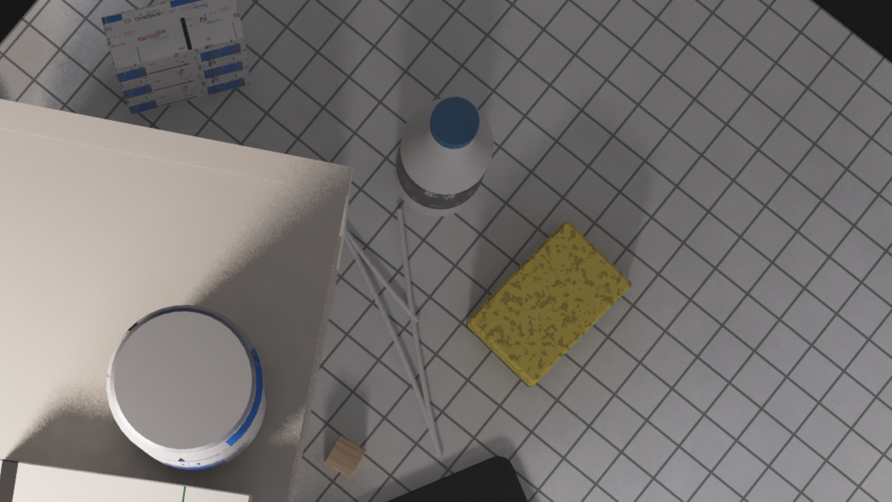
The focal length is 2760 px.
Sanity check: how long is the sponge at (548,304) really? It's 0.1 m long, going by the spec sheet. 0.1 m
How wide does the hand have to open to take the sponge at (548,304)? Roughly 0.06 m
